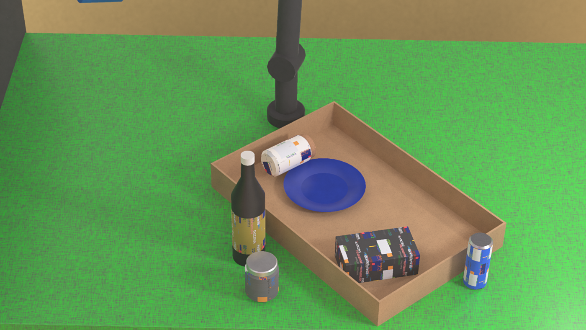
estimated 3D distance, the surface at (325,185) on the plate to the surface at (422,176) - 24 centimeters
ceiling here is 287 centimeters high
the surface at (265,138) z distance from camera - 306 centimeters
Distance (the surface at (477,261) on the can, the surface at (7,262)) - 107 centimeters
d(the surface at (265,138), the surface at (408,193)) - 38 centimeters
